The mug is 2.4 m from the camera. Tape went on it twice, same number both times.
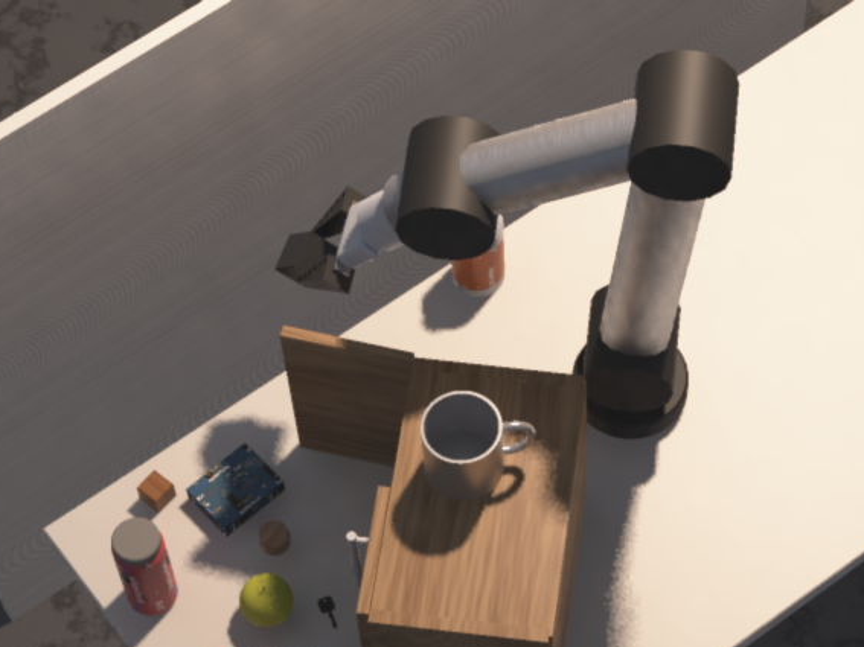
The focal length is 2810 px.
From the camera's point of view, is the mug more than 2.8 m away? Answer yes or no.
No
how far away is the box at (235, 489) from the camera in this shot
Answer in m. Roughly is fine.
2.6 m
